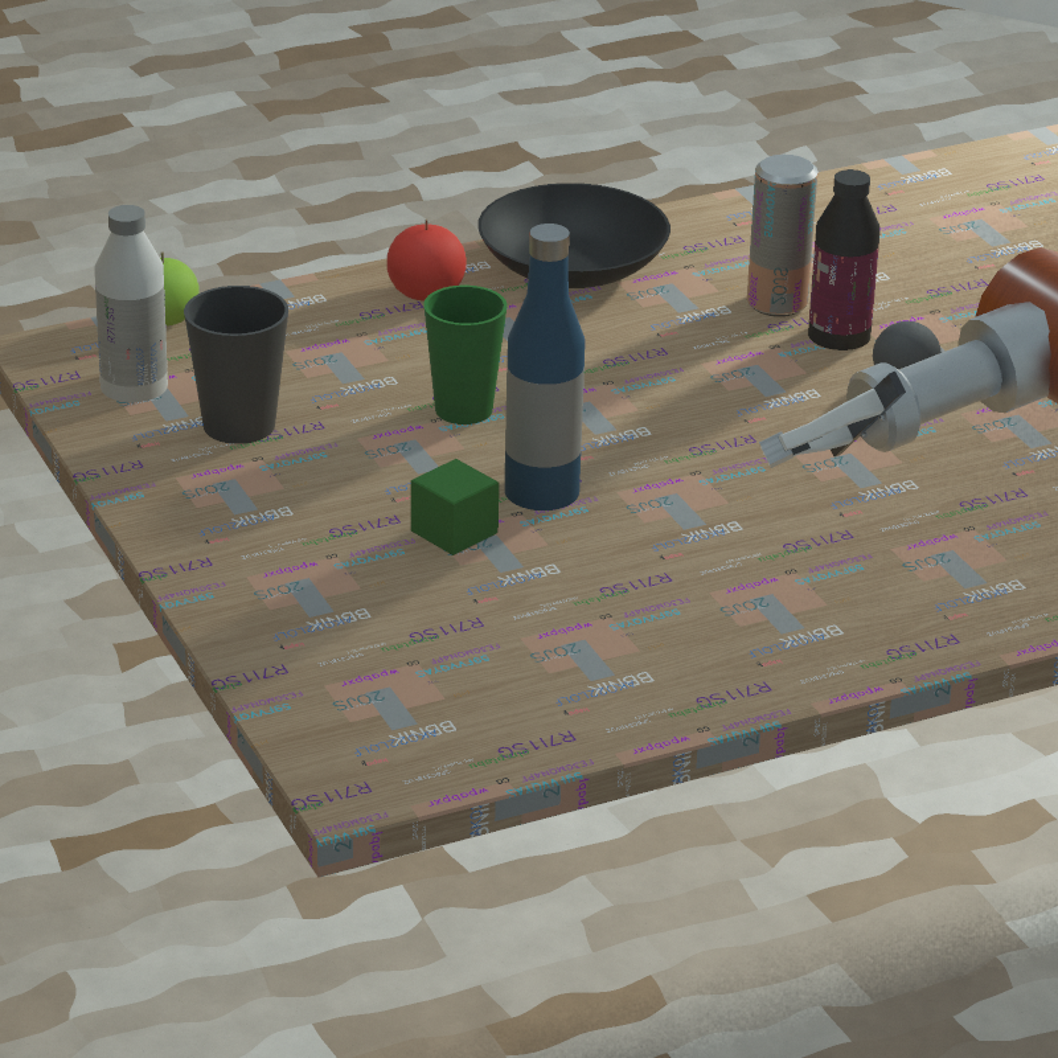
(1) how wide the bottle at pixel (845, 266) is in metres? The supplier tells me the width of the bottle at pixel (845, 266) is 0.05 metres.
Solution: 0.05 metres.
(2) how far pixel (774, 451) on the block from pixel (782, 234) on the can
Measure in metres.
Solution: 0.59 metres.
